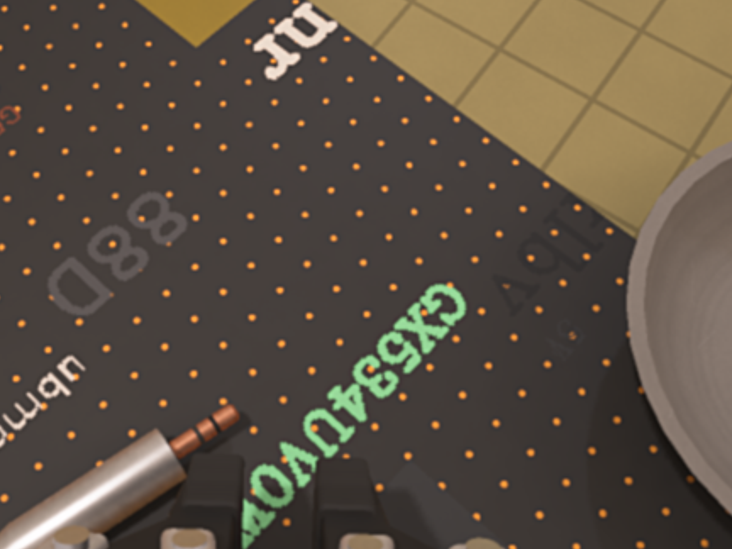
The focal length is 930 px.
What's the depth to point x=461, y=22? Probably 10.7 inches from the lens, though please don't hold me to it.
The range from the camera to point x=461, y=22 is 8.9 inches.
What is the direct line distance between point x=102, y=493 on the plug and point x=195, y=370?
From point x=102, y=493 on the plug to point x=195, y=370 it is 1.2 inches.
